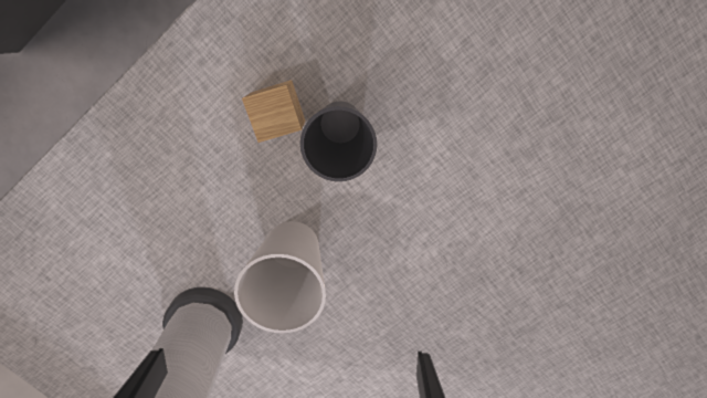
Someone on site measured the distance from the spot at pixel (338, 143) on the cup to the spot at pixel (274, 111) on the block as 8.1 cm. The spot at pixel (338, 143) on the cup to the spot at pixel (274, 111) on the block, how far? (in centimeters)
8.1 cm
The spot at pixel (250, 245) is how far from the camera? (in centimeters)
roughly 53.1 cm
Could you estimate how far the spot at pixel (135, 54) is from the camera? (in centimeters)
roughly 107 cm
